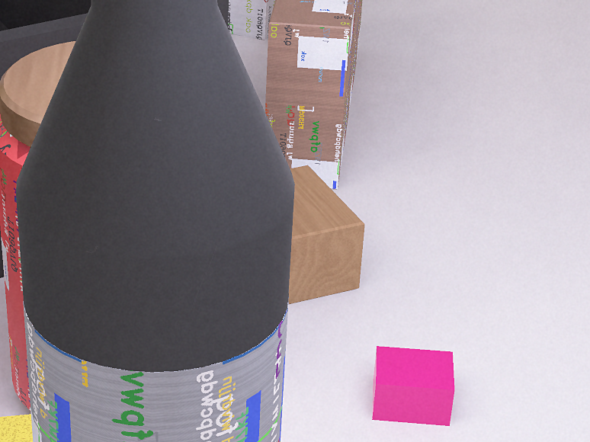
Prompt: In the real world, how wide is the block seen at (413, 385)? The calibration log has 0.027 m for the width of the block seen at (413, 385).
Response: 0.027 m wide.

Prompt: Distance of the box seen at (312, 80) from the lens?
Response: That's 0.599 m.

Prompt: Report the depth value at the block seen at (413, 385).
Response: It's 0.488 m away.

